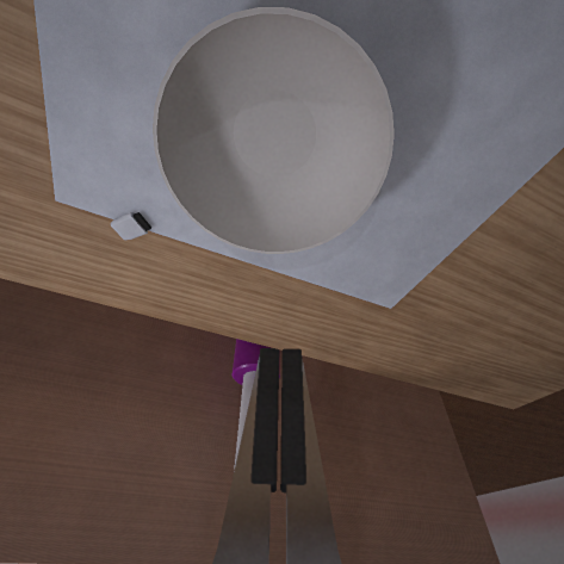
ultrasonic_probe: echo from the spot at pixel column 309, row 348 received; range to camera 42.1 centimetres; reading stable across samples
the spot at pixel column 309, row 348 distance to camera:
42.1 centimetres.
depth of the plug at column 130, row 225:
27.5 centimetres.
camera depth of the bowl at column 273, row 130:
22.3 centimetres.
